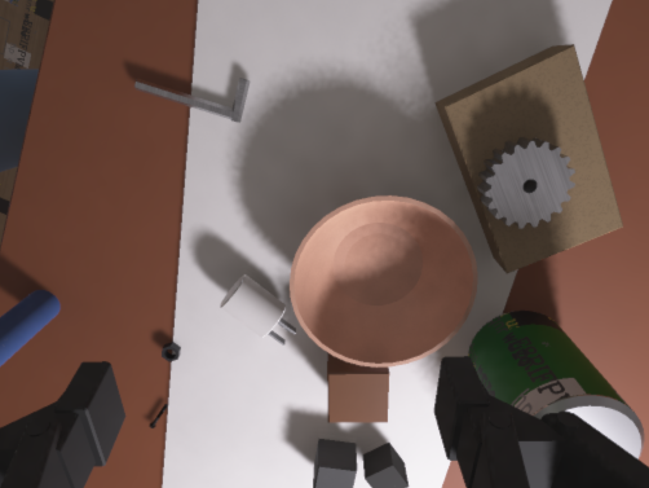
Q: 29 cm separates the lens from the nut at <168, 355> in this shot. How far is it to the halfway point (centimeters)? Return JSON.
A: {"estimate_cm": 14.5}
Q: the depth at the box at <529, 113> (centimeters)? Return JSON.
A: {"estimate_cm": 22.2}
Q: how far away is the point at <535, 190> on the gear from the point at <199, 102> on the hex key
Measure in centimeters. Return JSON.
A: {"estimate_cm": 16}
